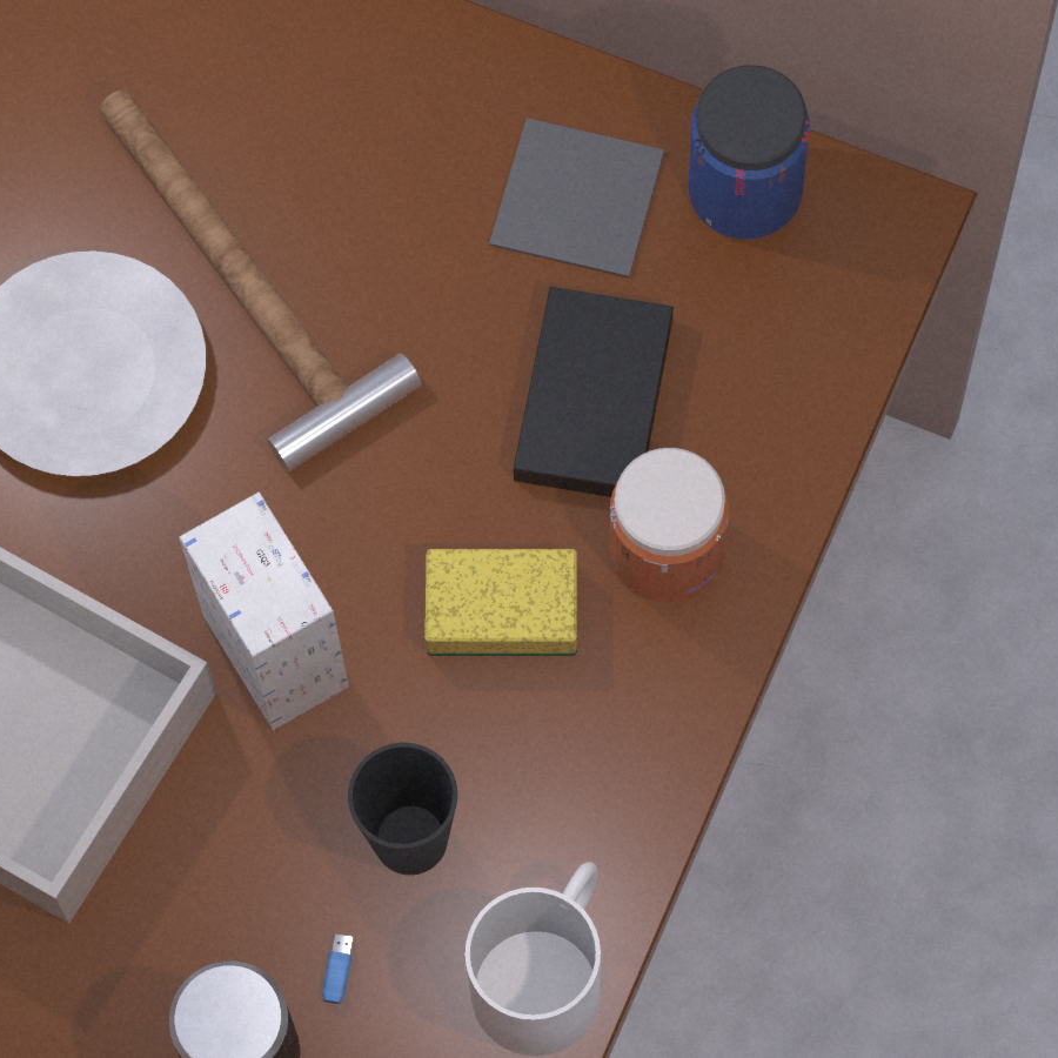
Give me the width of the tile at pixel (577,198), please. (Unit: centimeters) 10 centimeters
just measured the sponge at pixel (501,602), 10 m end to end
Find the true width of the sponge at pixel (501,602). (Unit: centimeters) 7 centimeters
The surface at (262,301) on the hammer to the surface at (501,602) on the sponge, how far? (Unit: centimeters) 28 centimeters
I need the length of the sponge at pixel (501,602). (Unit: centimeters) Roughly 10 centimeters. The 10 m figure must have the wrong number or unit.
